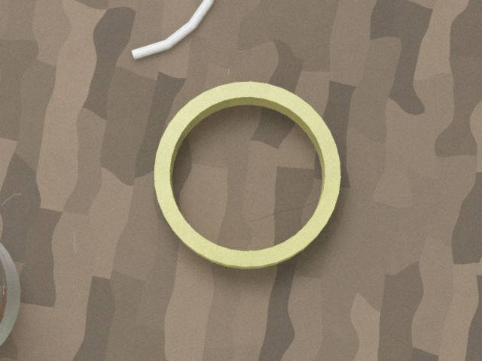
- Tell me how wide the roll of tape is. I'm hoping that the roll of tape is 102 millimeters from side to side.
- about 91 millimeters
